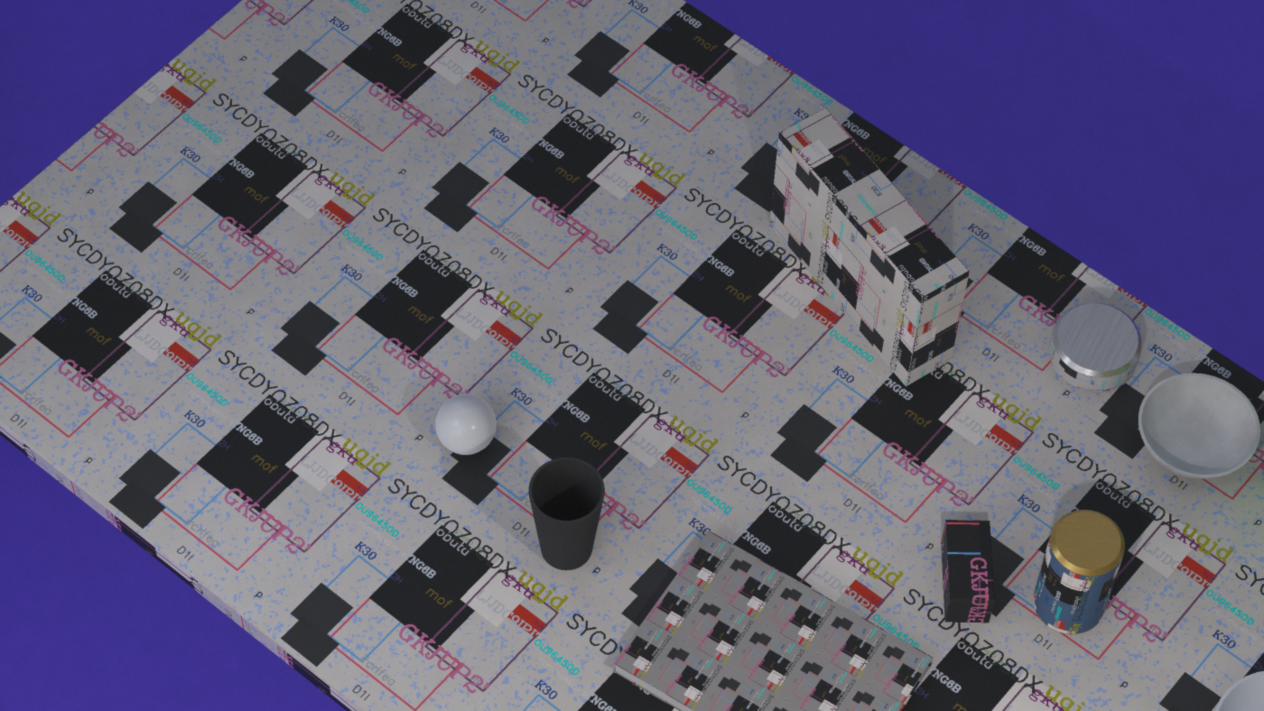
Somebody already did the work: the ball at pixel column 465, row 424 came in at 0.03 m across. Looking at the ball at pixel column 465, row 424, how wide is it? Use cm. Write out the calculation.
Physical size = 3.0 cm (from the question)
So the width is 3.0 cm.
